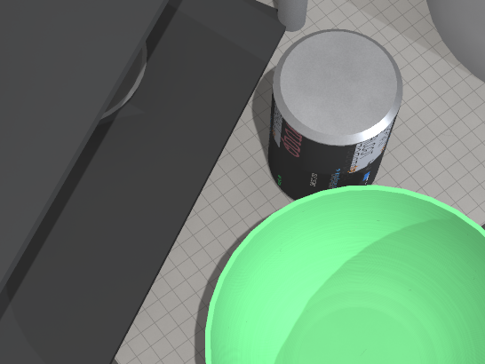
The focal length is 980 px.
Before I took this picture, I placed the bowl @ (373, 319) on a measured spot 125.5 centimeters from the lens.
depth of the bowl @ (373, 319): 125.5 centimeters
